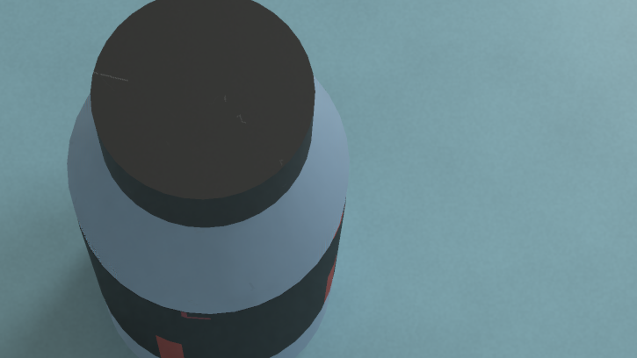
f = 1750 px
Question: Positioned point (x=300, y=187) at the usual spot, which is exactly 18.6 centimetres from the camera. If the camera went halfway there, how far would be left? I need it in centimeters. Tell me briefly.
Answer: Going by the figure you gave, it's 9.3 centimetres.

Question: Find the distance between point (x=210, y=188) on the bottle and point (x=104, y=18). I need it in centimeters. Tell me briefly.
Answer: I get 8.8 centimetres.

